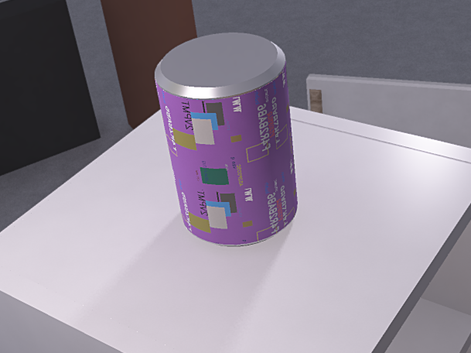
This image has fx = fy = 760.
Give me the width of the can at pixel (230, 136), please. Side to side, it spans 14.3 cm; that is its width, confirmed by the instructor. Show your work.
Real span ≈ 14.3 cm (from the question)
There's nothing to calculate: the width is 14.3 cm.
